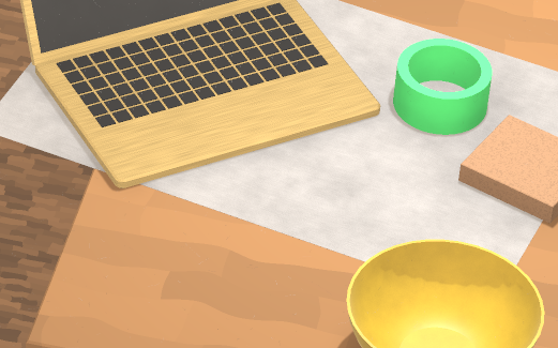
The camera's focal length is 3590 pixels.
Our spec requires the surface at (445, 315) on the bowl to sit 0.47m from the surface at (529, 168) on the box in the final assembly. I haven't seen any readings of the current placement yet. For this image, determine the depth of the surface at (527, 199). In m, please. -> 3.62
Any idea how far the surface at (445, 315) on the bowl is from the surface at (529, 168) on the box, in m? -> 0.23
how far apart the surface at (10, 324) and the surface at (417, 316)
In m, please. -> 1.01
